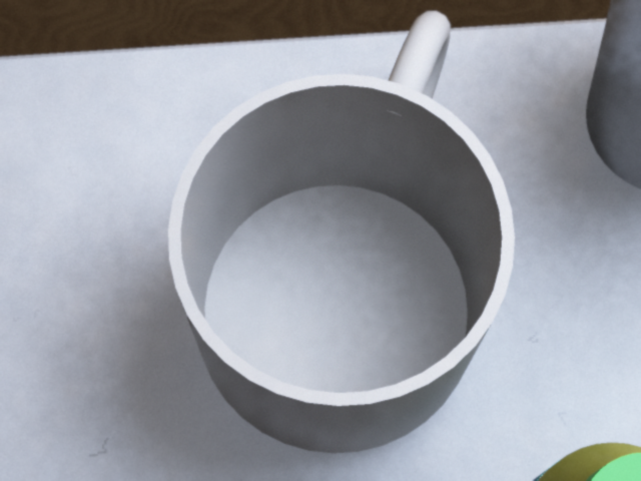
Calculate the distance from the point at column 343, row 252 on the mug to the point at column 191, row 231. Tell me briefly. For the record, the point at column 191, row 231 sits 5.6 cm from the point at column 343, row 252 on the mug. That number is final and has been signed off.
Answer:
5.6 cm, going by the figure you gave.
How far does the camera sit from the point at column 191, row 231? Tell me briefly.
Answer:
The depth is 28.4 cm.
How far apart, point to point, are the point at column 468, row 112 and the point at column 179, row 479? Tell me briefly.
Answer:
I get 11.6 cm.
